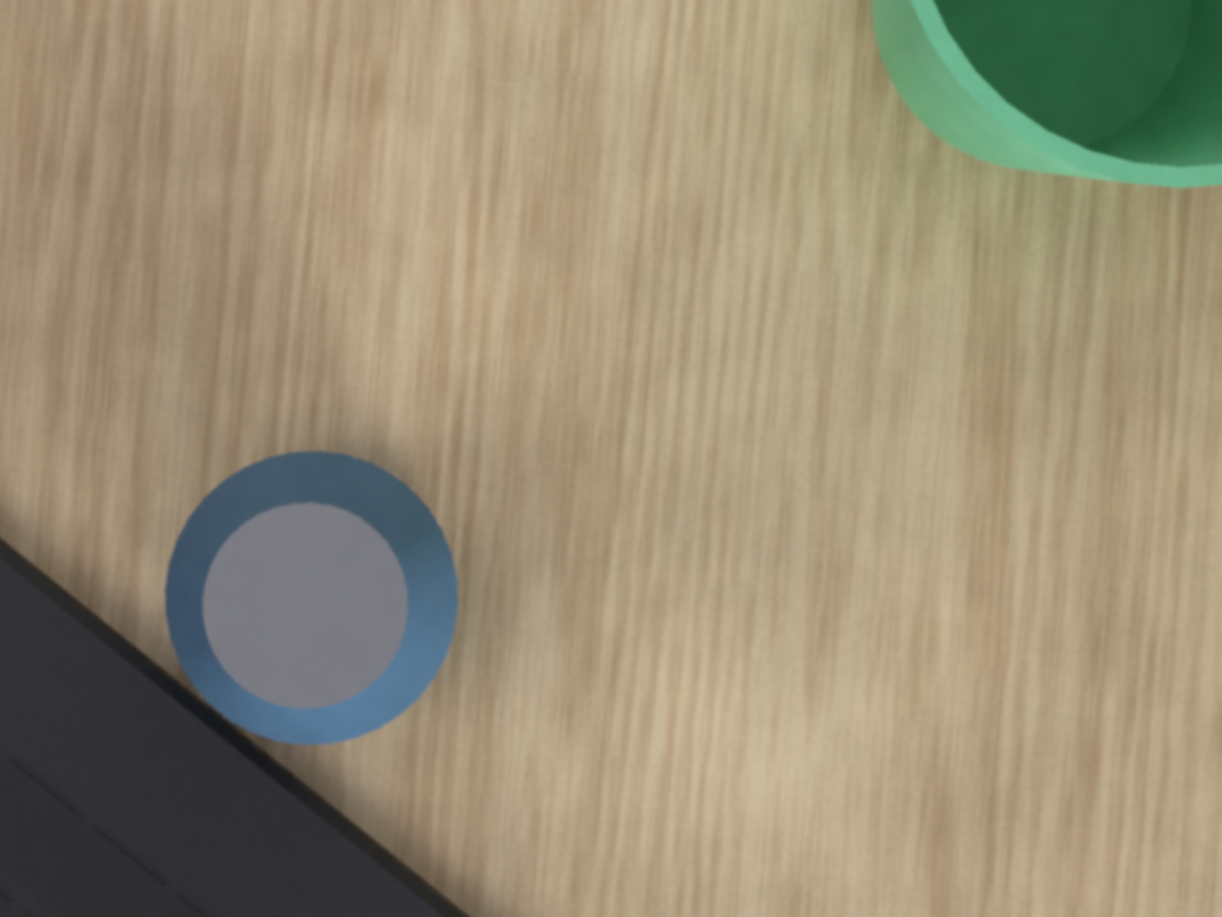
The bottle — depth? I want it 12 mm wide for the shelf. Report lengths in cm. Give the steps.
Real size ≈ 4.5 cm
Edges: (166, 597), (457, 597)
Apparent size = 457 - 166 = 291 px
Focal length ≈ 3260 px
Distance from the camera = focal length × real size / apparent size = 3260 × 4.5 / 291 = 50.4 cm
